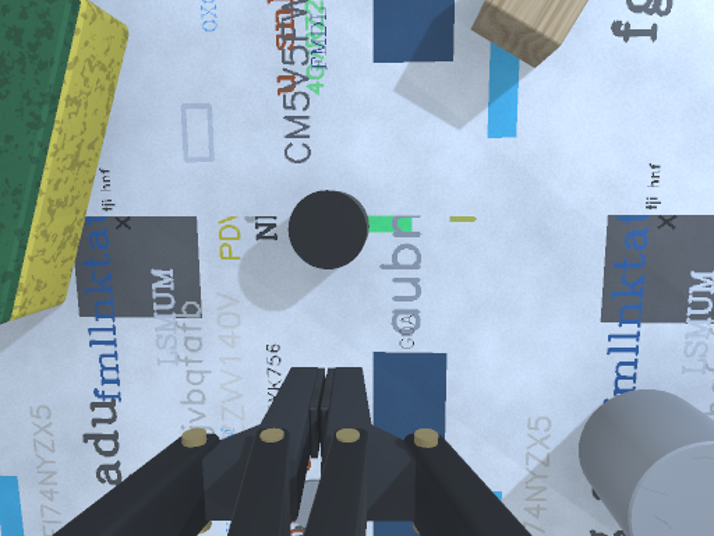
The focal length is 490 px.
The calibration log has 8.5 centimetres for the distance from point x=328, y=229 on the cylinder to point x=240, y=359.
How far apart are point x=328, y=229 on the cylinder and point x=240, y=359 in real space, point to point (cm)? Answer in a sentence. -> Measured in 3D, the distance from point x=328, y=229 on the cylinder to point x=240, y=359 is 8.5 centimetres.
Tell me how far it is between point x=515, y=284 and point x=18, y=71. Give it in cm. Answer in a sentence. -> Measured in 3D, the distance from point x=515, y=284 to point x=18, y=71 is 22 centimetres.
